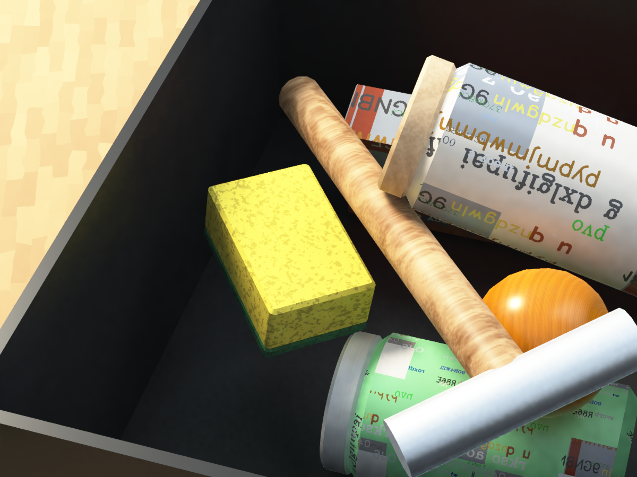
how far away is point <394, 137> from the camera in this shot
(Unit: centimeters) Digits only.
83
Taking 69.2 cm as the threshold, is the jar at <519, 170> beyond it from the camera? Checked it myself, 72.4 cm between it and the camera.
Yes.
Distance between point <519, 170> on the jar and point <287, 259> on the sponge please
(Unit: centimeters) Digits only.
13
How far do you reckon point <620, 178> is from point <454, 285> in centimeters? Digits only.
9.9
